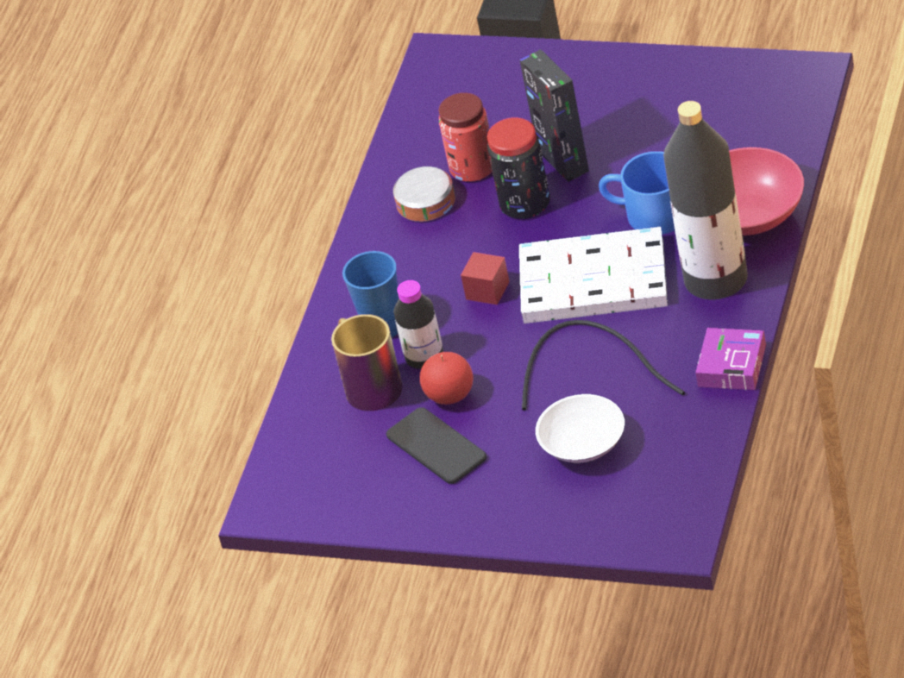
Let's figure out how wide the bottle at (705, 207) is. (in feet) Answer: 0.3 ft
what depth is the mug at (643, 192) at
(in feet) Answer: 18 ft
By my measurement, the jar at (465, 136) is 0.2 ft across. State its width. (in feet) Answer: 0.2 ft
